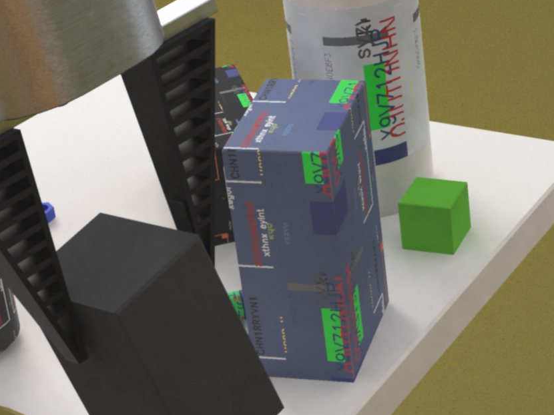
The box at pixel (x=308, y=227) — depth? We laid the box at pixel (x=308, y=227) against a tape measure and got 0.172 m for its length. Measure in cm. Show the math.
Actual size ≈ 17.2 cm (from the question)
Edge pixels: (289, 79), (321, 379)
Size in pixels = sqrt((321 - 289)^2 + (379 - 79)^2) = 302 px
Focal length ≈ 2100 px
Distance from the camera = focal length * actual size / size in pixels = 2100 * 17.2 / 302 = 119.6 cm
